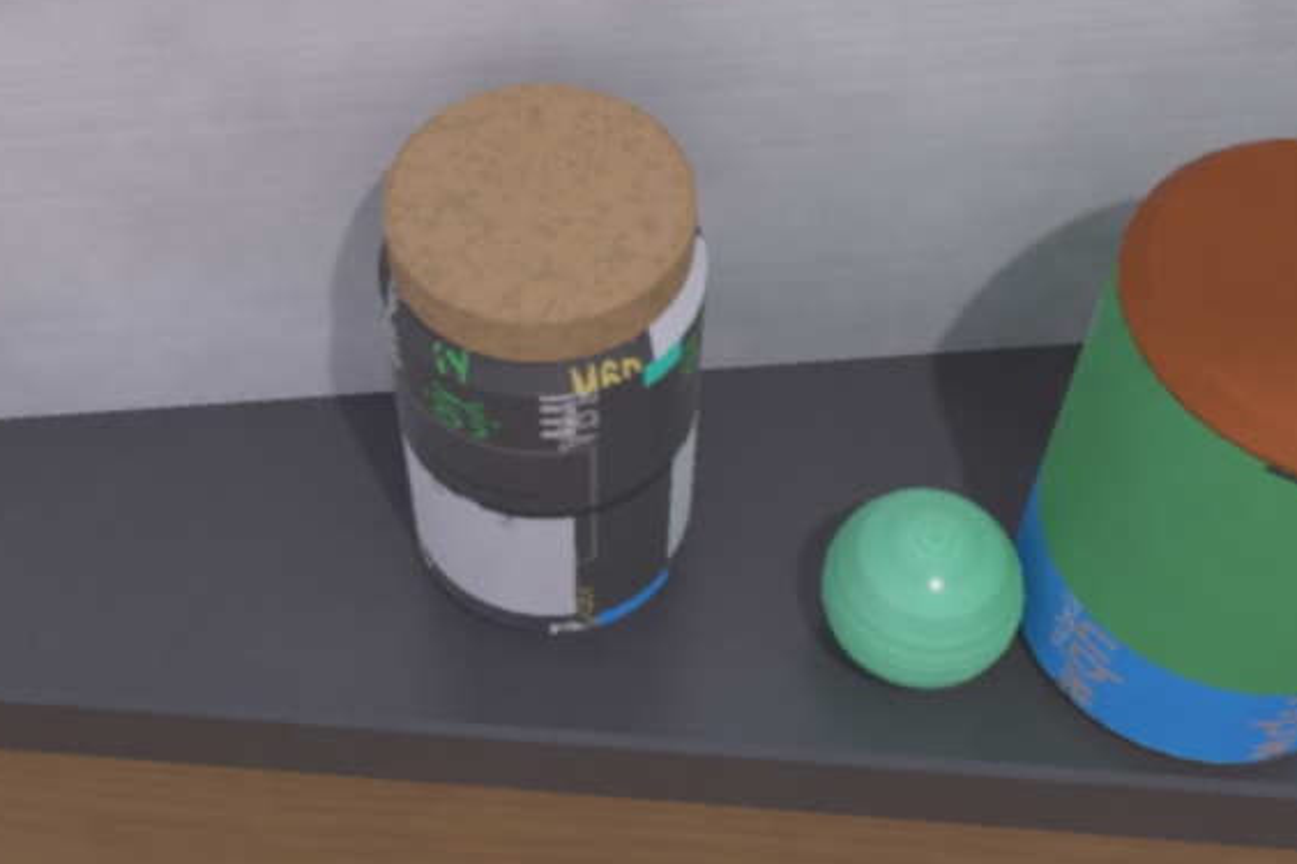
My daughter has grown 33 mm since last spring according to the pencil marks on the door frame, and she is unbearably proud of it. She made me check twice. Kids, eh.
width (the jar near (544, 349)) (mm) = 56
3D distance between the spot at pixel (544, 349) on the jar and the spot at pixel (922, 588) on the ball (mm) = 97
